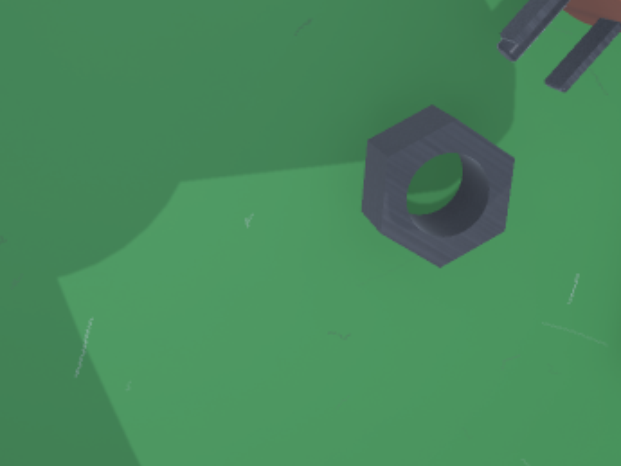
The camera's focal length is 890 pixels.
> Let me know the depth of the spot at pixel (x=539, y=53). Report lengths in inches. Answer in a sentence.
That's 6.9 inches.
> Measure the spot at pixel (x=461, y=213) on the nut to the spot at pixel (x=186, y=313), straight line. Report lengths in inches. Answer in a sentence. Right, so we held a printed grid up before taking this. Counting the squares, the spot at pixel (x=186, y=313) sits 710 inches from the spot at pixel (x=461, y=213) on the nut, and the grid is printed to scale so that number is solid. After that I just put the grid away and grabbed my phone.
710 inches can't be right. It looks like about 2.3 inches.
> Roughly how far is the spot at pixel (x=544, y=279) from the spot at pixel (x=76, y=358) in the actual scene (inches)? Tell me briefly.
Straight line: 3.9 inches.
